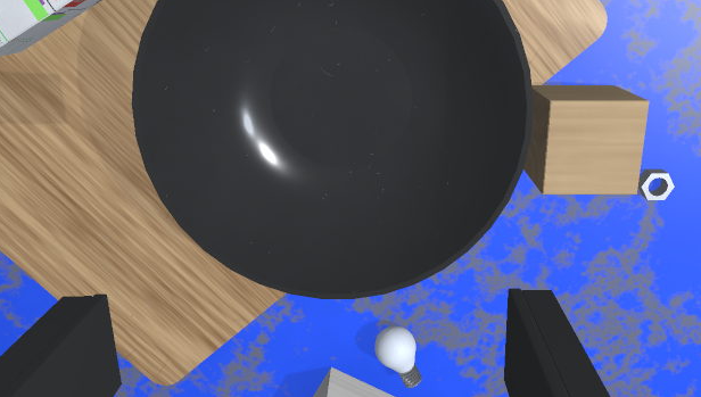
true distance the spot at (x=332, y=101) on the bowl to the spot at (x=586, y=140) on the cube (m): 0.13
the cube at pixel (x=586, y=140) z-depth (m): 0.28
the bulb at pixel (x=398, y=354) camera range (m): 0.36
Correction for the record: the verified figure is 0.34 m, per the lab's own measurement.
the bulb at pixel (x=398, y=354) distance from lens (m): 0.34
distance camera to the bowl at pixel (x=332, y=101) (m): 0.31
